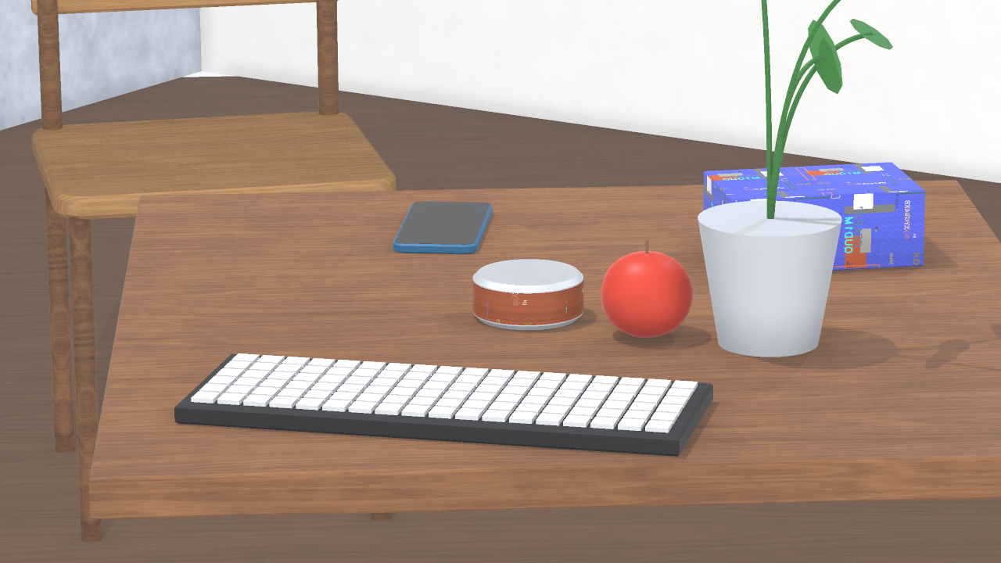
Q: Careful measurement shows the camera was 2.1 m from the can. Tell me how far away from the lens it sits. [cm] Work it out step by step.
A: Depth = 210.0 cm (given)
There's nothing to calculate: the depth is 210.0 cm.
